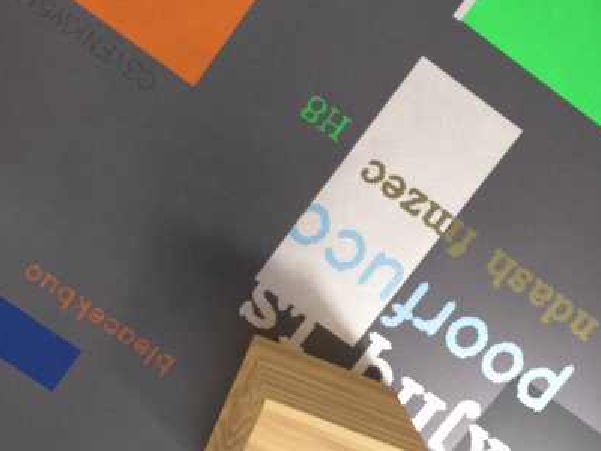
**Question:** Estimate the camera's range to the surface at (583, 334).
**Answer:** 0.224 m

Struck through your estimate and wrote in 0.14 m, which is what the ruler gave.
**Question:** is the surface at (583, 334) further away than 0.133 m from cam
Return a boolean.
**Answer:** True

